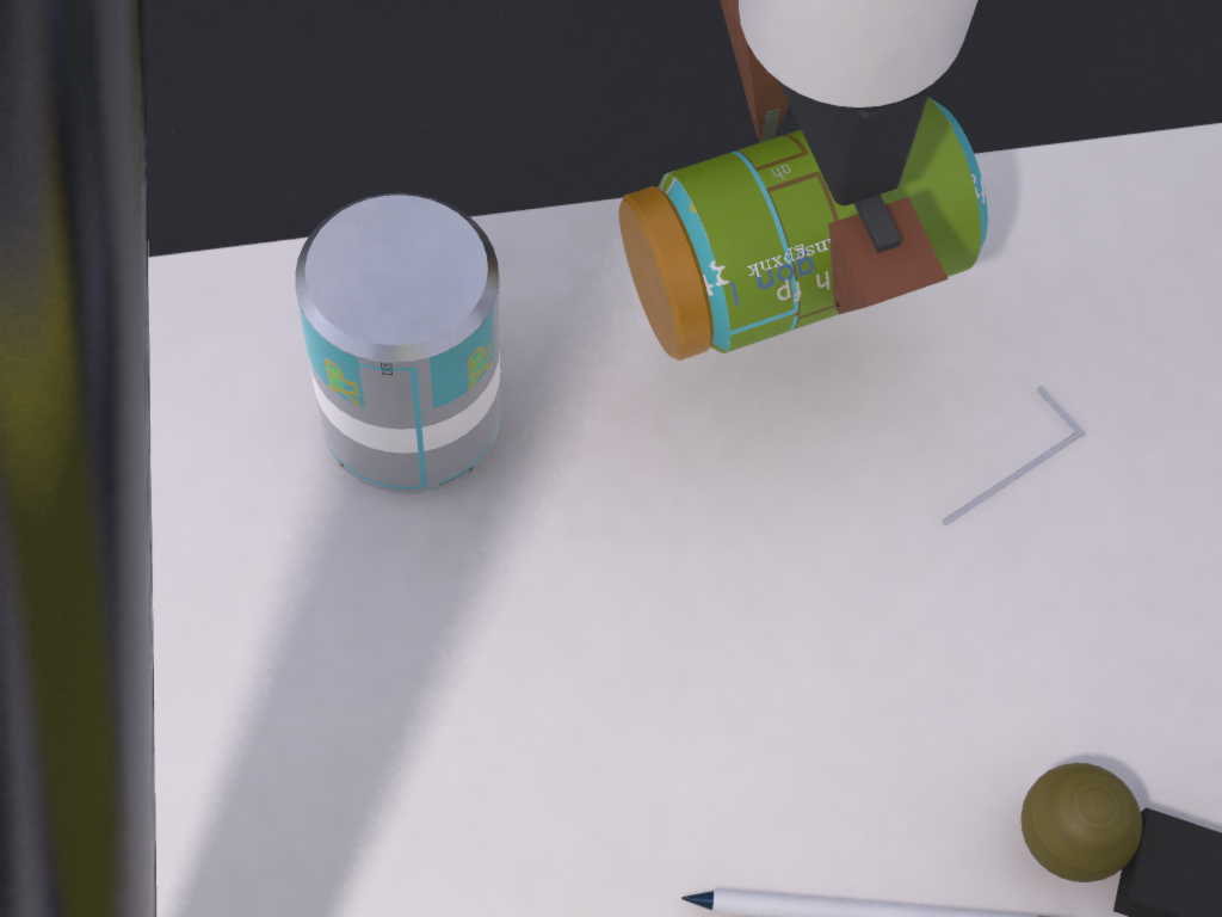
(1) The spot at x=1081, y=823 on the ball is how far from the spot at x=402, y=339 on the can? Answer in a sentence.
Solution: The 3D distance between the spot at x=402, y=339 on the can and the spot at x=1081, y=823 on the ball comes to 29.5 centimeters.
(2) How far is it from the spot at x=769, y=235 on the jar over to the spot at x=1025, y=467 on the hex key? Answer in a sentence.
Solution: Going straight from the spot at x=769, y=235 on the jar to the spot at x=1025, y=467 on the hex key covers 16.1 centimeters.
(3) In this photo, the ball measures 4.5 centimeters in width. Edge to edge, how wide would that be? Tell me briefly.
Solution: The true width of the ball is 4.5 centimeters.
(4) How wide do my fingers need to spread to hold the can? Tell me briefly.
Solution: For the can, the width is 7.7 centimeters.
